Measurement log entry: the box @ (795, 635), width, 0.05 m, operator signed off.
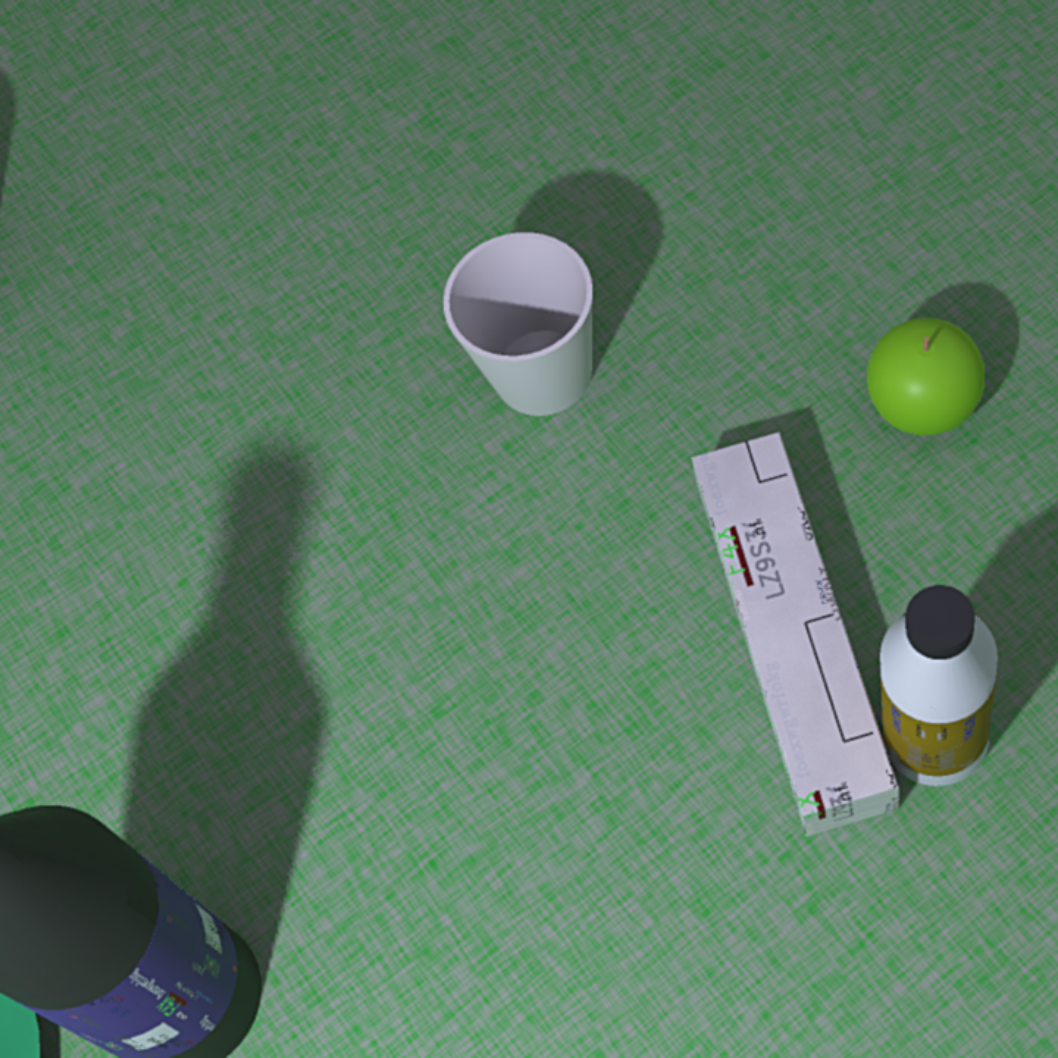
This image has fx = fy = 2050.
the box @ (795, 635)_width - 0.05 m.
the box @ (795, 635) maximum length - 0.21 m.
